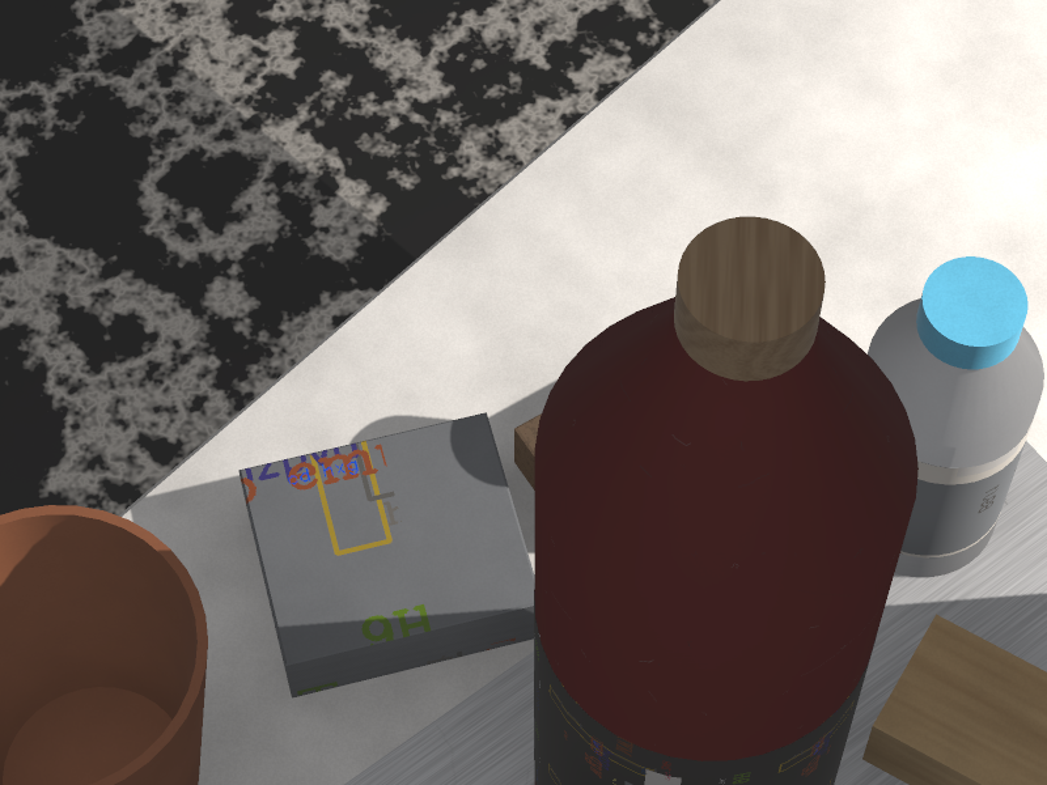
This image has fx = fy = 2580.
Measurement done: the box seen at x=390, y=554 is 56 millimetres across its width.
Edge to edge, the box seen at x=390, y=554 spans 56 millimetres.
